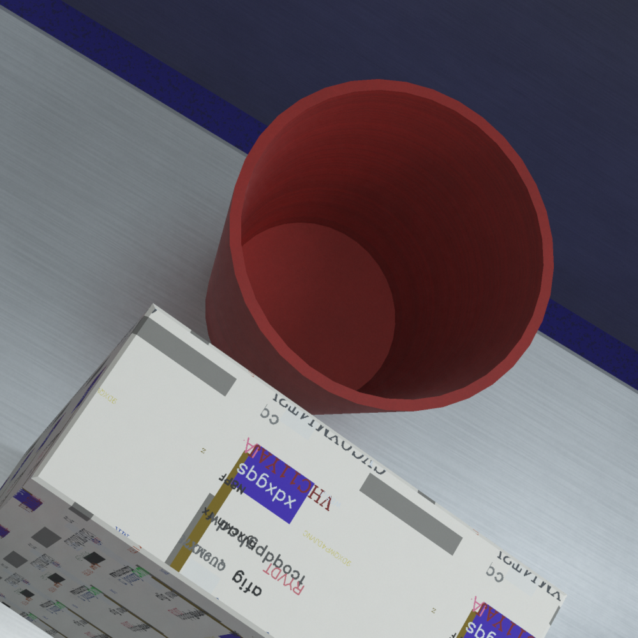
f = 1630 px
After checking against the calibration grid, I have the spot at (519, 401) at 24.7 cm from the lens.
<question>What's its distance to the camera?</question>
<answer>24.7 cm</answer>
